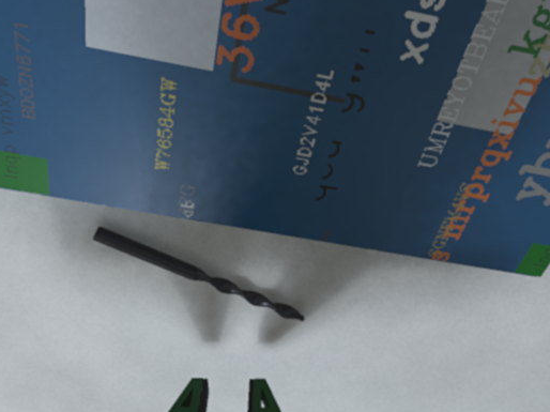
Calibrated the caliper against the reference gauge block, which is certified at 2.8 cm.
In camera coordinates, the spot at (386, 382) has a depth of 14.5 cm.
